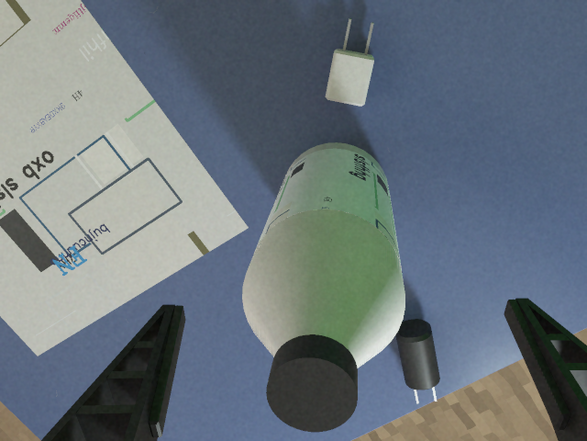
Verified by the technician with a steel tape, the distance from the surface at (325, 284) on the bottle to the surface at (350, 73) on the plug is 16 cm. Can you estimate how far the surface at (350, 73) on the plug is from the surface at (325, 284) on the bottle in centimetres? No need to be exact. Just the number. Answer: 16
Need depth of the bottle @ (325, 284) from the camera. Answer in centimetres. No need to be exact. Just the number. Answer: 21
